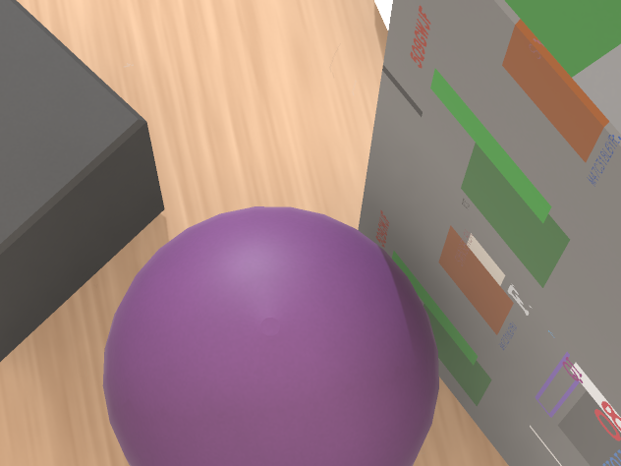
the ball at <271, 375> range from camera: 28.5cm
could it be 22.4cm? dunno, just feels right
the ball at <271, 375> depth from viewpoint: 28.5cm
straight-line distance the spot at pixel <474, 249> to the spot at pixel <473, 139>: 3.8cm
